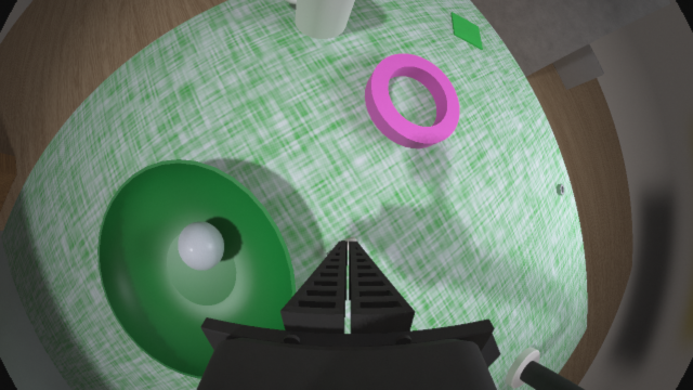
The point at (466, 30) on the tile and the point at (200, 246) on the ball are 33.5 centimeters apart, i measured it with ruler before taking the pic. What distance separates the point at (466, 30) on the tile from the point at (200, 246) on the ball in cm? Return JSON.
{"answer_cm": 33.5}
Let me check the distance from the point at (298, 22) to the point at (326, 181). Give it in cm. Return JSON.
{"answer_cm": 14}
